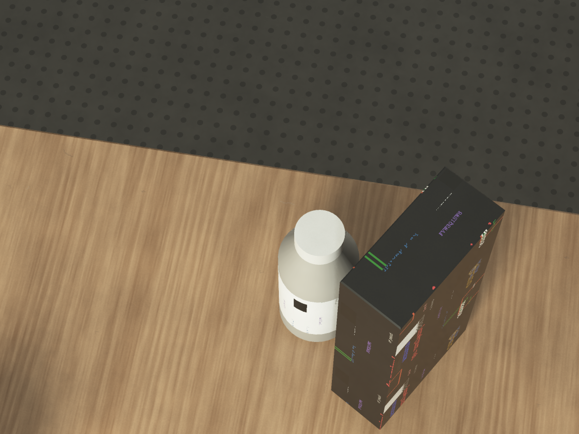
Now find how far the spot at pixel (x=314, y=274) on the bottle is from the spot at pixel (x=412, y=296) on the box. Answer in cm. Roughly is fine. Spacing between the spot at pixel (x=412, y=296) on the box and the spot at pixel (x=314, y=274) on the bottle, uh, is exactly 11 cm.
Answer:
11
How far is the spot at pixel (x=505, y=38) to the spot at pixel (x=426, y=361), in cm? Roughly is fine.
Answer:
117
